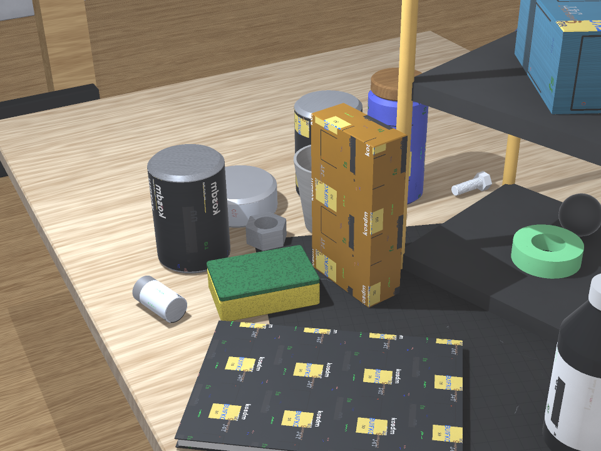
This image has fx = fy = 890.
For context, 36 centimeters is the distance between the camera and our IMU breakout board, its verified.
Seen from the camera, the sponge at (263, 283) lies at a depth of 81 centimeters.
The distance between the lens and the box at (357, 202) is 78.3 centimeters.
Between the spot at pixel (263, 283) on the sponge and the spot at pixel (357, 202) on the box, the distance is 11.5 centimeters.
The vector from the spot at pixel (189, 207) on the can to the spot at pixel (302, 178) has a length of 12.8 centimeters.
